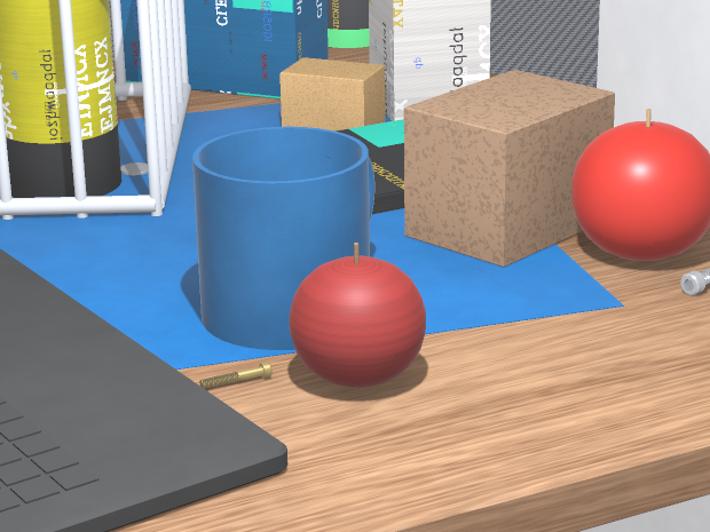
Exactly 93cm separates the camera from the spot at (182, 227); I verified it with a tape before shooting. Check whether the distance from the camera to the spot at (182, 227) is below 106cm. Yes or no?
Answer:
yes
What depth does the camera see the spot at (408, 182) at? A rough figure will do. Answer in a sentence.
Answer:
The z-distance from the camera to the spot at (408, 182) is 90cm.
